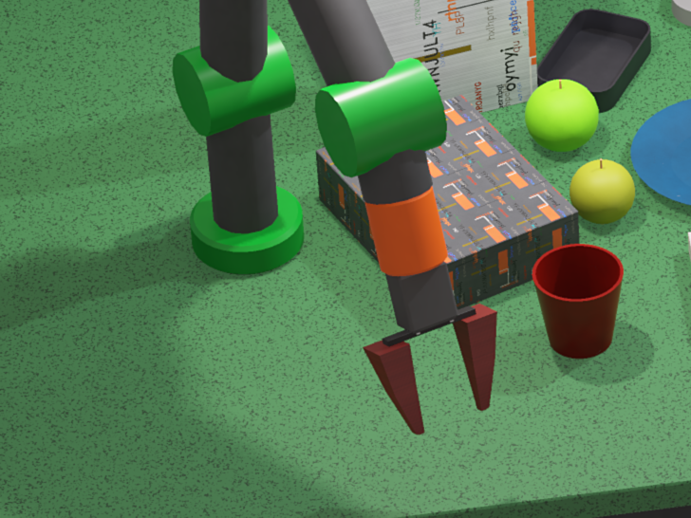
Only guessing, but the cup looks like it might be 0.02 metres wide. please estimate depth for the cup ~5.19 metres
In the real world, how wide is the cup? ~0.07 metres
